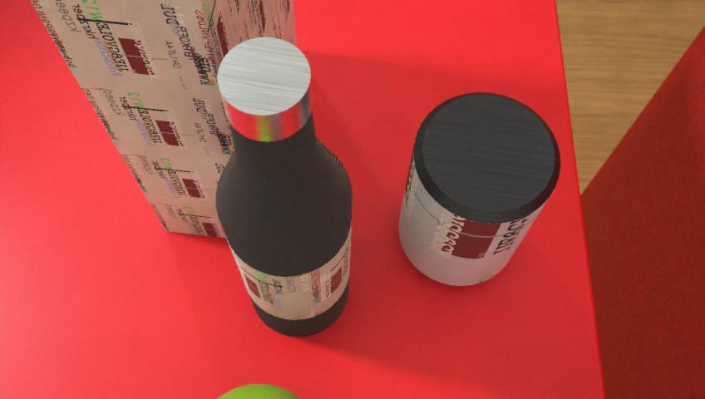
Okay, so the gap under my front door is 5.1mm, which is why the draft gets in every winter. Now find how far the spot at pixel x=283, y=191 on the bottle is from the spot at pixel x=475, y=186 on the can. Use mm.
115mm
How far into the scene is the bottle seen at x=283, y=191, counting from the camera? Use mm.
277mm
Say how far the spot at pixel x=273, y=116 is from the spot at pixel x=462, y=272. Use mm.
219mm
